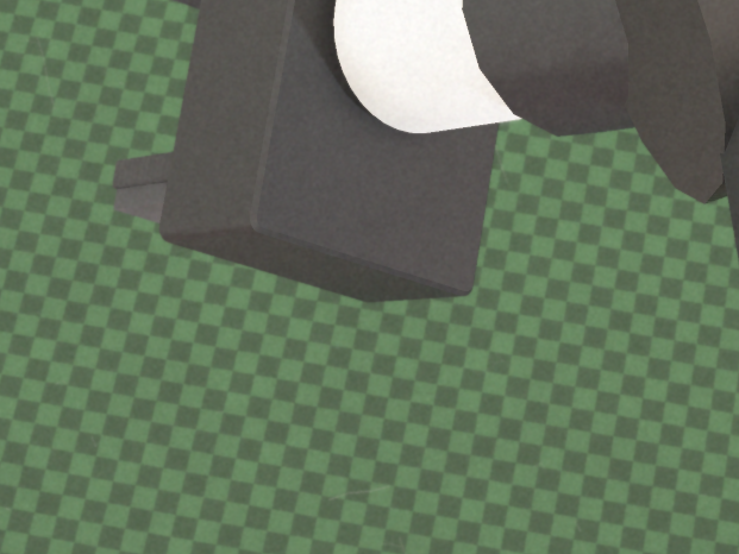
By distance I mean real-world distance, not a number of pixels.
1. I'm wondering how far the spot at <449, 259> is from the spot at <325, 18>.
2.3 in
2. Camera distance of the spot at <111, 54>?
72 in
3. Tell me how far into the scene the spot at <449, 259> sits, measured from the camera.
20.7 in
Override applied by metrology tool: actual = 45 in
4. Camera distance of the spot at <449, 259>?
45 in
